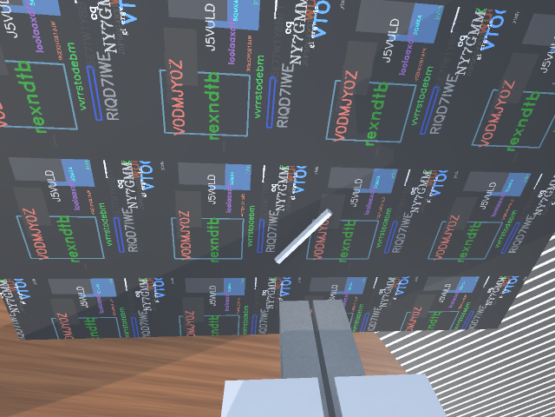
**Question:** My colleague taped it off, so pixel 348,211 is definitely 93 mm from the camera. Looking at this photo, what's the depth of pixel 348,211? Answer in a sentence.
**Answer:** It's 93 mm.

